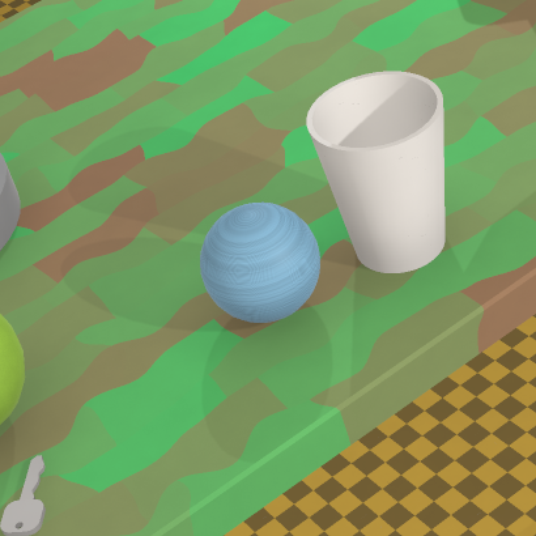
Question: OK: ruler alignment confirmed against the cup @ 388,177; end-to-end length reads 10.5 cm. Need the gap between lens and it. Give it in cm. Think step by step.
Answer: True size = 10.5 cm (from the question)
Endpoints: (373, 74), (380, 271)
Size in pixels = √((380 − 373)² + (271 − 74)²) = 197 px
Focal length ≈ 1430 px
Distance from the camera = focal length × true size / size in pixels = 1430 × 10.5 / 197 = 76.2 cm
